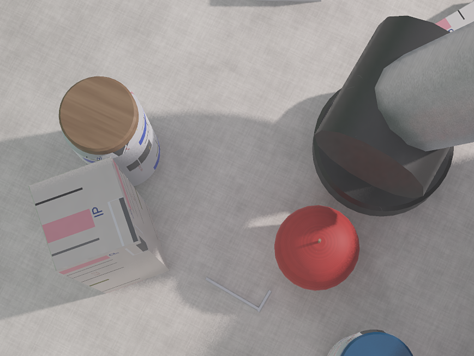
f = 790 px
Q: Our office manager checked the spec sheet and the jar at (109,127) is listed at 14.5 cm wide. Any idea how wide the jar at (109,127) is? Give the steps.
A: Actual size = 14.5 cm (your figure)
No estimate is needed, so the answer is 14.5 cm.
